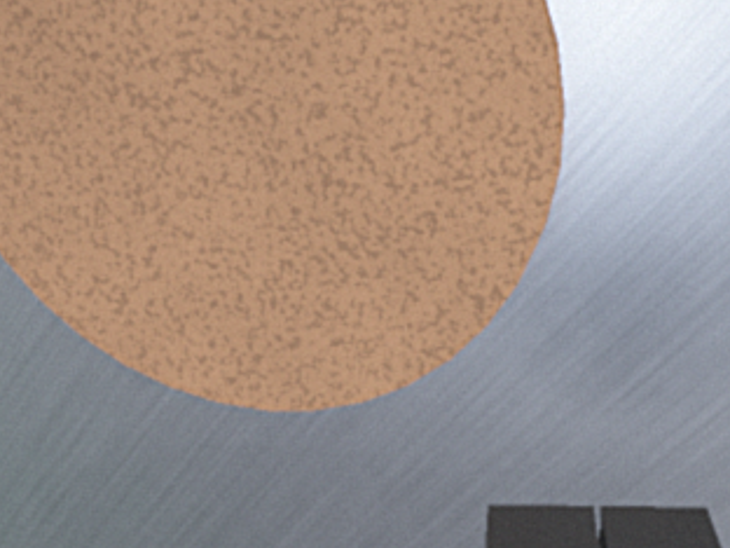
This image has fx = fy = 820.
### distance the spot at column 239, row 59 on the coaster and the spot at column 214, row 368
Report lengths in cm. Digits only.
5.3

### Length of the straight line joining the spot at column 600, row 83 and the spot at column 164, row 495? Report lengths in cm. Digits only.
11.3

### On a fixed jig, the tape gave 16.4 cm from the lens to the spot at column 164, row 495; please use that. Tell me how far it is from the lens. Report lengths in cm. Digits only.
16.4

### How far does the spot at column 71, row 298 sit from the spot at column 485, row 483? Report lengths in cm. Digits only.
7.5

